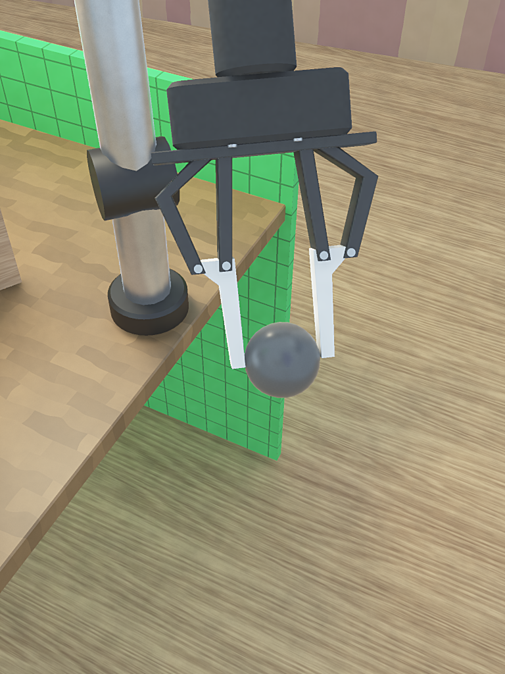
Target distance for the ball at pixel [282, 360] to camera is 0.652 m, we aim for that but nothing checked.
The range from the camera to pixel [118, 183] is 0.716 m.
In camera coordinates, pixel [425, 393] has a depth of 1.636 m.
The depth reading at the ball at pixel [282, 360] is 0.386 m.
